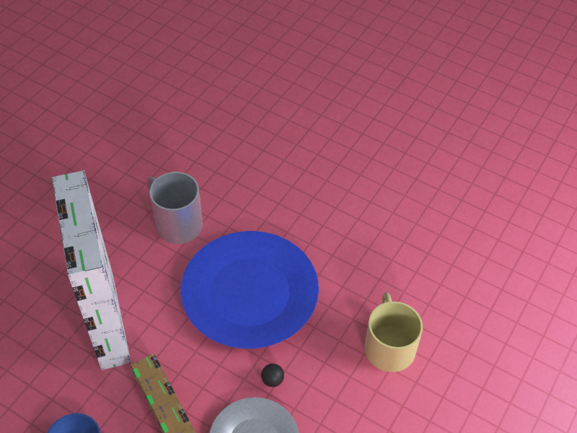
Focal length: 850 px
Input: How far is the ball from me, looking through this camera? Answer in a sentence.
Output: The range from the camera to the ball is 1.43 m.
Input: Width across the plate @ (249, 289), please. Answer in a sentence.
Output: In reality, the plate @ (249, 289) is 0.25 m wide.
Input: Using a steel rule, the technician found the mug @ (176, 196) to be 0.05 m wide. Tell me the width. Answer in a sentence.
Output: For the mug @ (176, 196), the width is 0.05 m.
